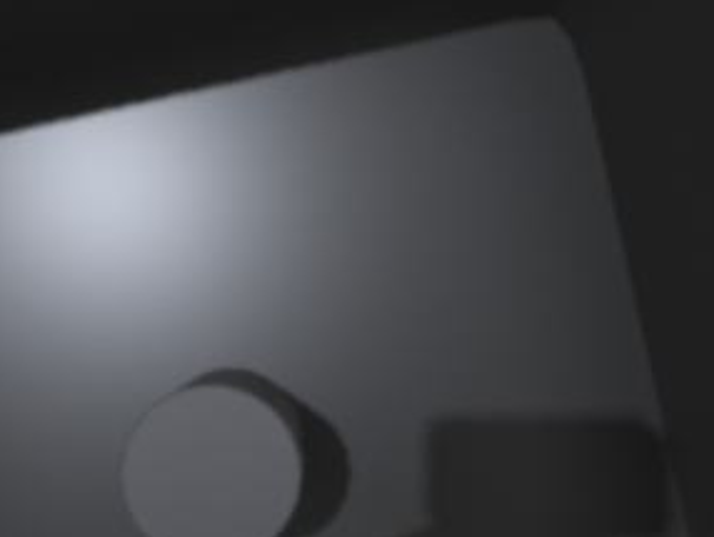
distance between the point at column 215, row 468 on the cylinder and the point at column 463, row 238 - 3.6 inches.
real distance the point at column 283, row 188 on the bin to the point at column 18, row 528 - 4.4 inches.
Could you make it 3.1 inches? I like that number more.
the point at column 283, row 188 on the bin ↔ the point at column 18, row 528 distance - 4.4 inches.
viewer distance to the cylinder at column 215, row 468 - 5.8 inches.
